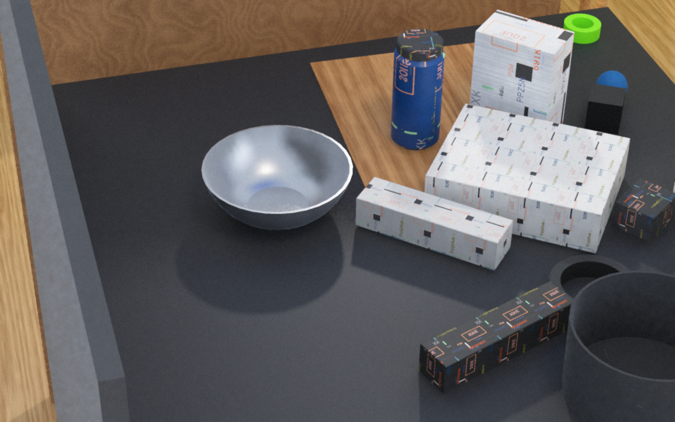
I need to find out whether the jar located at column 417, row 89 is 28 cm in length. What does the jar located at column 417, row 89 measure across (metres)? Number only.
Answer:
0.06
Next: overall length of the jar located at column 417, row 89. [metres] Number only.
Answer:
0.16
